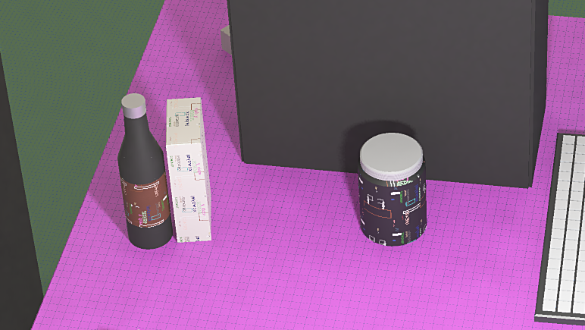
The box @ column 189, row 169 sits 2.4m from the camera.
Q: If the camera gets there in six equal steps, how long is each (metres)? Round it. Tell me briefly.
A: That would be 0.4m.
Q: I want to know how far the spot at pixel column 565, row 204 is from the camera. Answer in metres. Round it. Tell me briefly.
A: It's 2.5m away.
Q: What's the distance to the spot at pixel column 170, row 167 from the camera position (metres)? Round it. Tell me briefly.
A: Depth: 2.4m.
